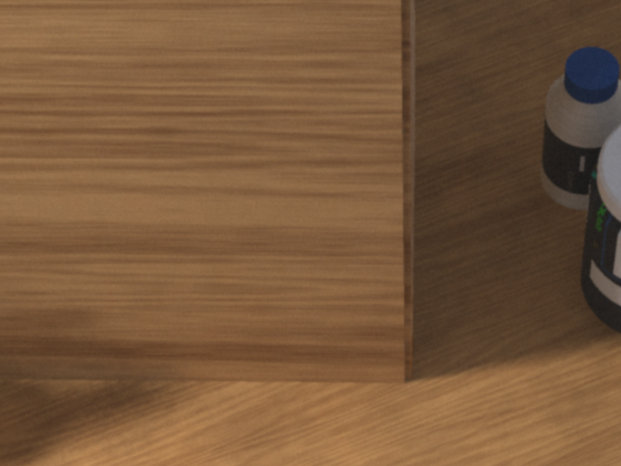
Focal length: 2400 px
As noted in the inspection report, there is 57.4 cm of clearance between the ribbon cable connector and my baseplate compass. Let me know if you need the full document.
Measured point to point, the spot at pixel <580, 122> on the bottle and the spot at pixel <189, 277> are 24.2 cm apart.
